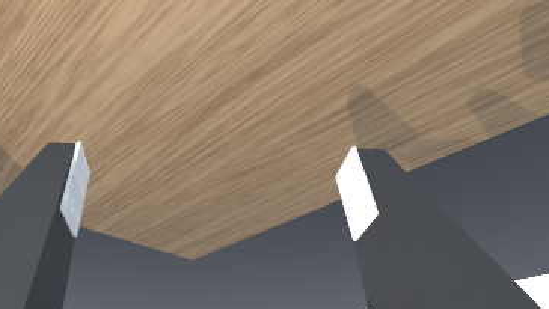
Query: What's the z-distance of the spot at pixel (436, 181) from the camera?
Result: About 232.6 centimeters
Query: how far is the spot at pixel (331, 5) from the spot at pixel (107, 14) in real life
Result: About 23.4 centimeters
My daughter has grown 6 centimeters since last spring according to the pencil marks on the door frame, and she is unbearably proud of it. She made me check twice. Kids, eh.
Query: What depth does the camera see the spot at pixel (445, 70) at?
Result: About 52.5 centimeters
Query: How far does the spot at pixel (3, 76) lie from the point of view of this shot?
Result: About 42 centimeters
